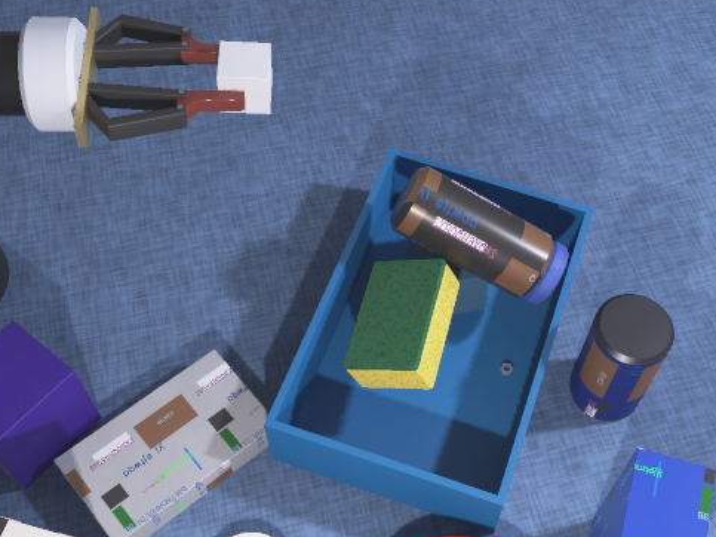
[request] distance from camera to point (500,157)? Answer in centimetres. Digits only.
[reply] 102.9
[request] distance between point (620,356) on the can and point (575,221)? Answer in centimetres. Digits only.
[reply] 18.5
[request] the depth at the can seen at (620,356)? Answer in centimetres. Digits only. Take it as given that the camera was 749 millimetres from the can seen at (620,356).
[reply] 74.9
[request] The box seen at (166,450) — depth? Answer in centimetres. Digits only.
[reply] 80.7
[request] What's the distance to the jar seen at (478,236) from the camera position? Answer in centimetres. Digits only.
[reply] 79.6
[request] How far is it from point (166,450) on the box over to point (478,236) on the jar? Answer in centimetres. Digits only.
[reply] 30.3
